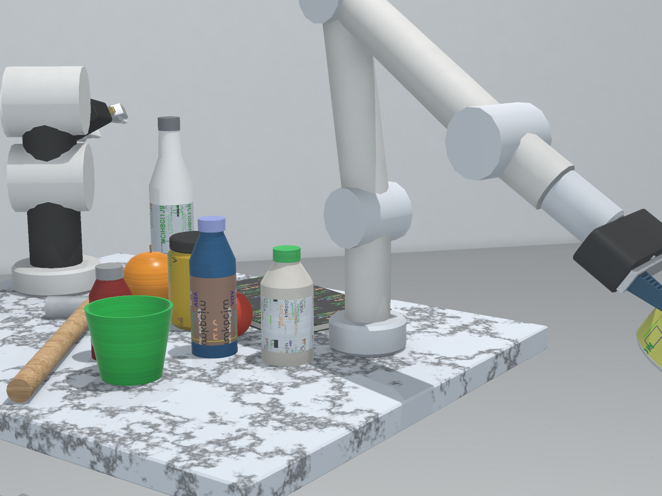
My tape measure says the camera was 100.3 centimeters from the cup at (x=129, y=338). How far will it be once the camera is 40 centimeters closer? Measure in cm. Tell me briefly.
That comes to 60.3 centimeters.

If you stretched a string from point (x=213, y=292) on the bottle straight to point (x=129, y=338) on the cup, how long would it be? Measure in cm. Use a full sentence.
A string stretched from point (x=213, y=292) on the bottle to point (x=129, y=338) on the cup would measure 11 centimeters.

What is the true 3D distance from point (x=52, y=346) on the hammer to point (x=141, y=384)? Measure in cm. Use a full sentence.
Measured point to point, point (x=52, y=346) on the hammer and point (x=141, y=384) are 10.3 centimeters apart.

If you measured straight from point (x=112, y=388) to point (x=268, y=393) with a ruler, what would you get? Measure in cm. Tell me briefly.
Straight-line distance, point (x=112, y=388) to point (x=268, y=393): 14 centimeters.

